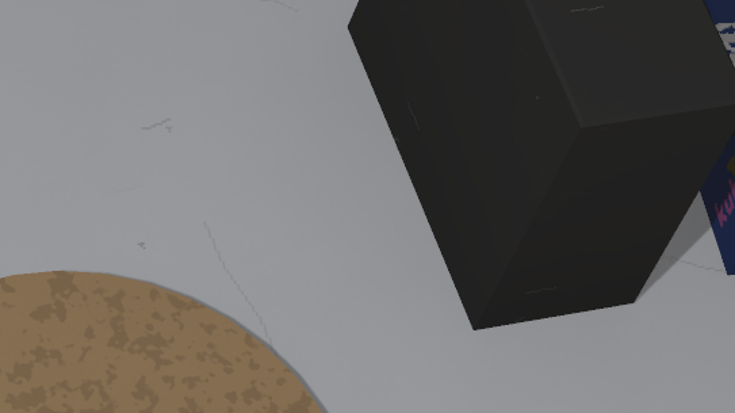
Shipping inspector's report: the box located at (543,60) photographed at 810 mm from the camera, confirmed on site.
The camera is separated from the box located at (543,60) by 810 mm.
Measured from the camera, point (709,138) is 822 mm away.
